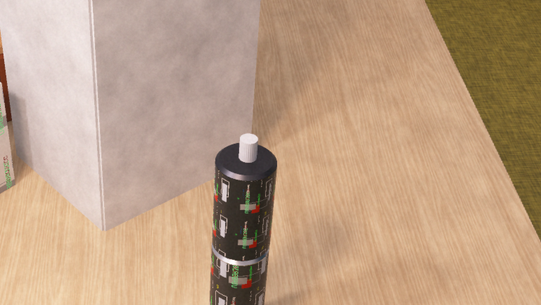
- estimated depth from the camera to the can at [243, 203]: 96.4 centimeters
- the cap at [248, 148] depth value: 95.3 centimeters
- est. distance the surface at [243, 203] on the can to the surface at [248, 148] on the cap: 6 centimeters
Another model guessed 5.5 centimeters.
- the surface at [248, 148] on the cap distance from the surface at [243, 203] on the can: 6 centimeters
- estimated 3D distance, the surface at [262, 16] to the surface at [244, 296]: 87.4 centimeters
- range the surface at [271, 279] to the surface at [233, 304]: 17.1 centimeters
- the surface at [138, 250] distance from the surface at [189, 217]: 9.7 centimeters
